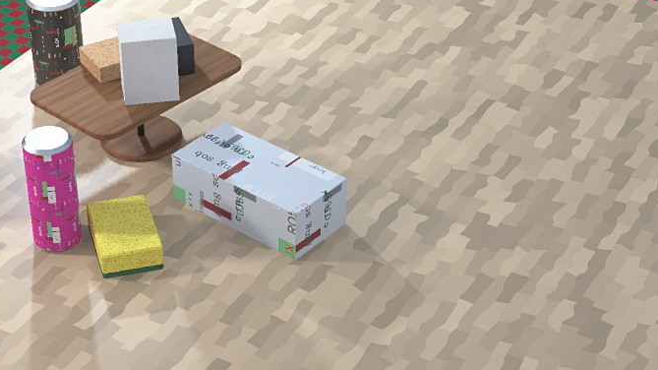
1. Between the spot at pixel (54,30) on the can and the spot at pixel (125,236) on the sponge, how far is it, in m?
0.37
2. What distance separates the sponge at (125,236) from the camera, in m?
1.54
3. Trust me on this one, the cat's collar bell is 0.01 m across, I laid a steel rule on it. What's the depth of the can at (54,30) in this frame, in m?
1.79
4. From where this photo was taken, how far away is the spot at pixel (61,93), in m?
1.67
